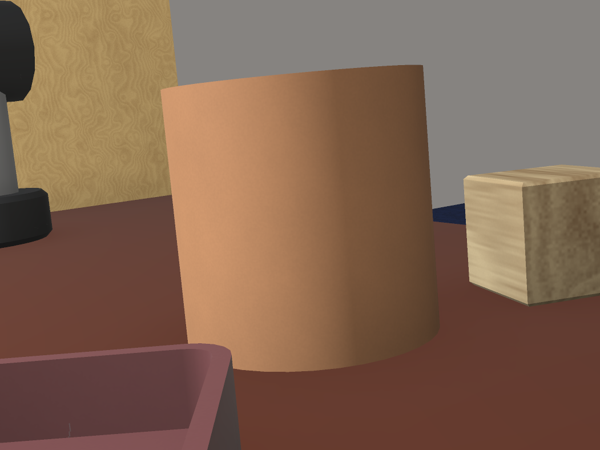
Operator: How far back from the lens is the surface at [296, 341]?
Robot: 24.9 cm
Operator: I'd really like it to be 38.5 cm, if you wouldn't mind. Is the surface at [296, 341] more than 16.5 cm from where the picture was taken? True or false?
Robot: true
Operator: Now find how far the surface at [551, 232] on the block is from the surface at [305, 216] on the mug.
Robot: 10.5 cm
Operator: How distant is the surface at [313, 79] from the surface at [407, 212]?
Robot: 5.2 cm
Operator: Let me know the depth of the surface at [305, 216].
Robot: 24.3 cm
